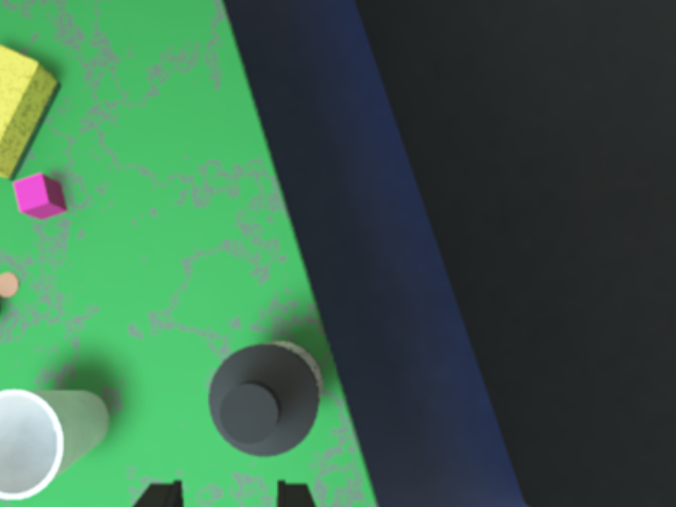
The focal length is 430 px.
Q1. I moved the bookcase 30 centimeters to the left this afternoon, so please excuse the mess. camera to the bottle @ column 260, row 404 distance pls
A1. Close to 20.5 centimeters.

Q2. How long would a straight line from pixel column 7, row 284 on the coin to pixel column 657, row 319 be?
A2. Roughly 58.4 centimeters.

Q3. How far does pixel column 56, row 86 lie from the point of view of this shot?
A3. 38.8 centimeters.

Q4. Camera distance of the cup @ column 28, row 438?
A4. The camera is 30.3 centimeters from the cup @ column 28, row 438.

